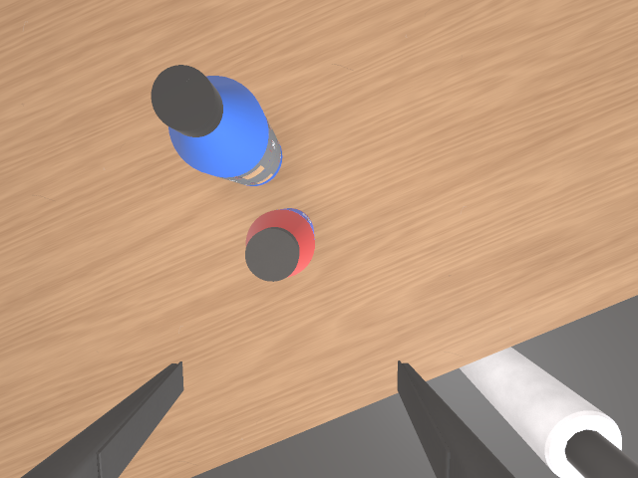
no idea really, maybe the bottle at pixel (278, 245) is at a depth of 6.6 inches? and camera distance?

approximately 6.3 inches

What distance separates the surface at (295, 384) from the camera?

approximately 12.9 inches

